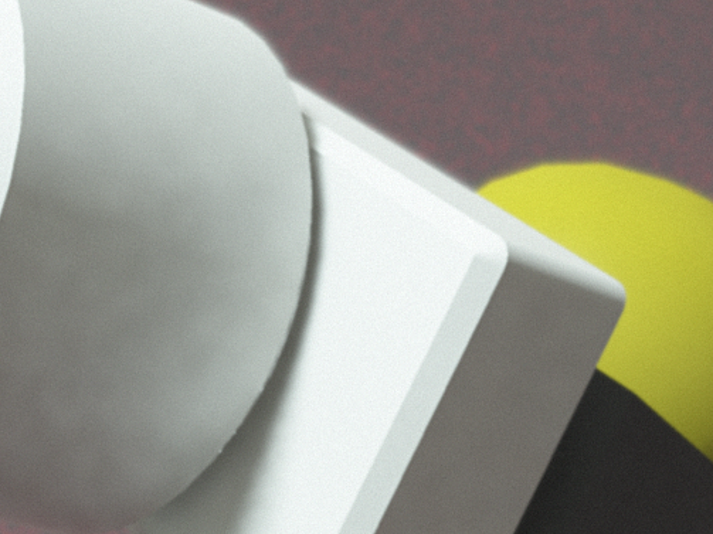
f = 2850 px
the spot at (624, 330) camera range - 37.1 cm
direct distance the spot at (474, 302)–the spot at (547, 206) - 7.8 cm
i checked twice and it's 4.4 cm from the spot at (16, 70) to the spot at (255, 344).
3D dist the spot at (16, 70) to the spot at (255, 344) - 4.4 cm
